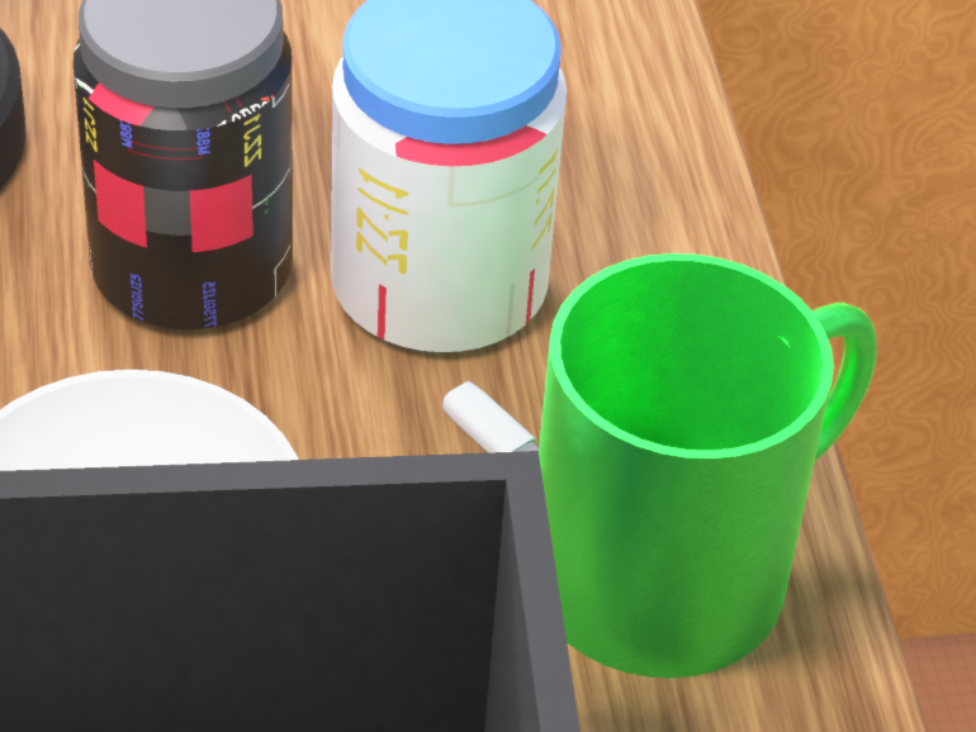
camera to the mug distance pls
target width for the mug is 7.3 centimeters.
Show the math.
True size ~ 8.2 cm
Opposite edges: (543, 416), (802, 513)
Size in the image = sqrt((802 - 543)**2 + (513 - 416)**2) = 277 px
Focal length ~ 2580 px
Distance from the camera = focal length * true size / size in the image = 2580 * 8.2 / 277 = 76.4 cm
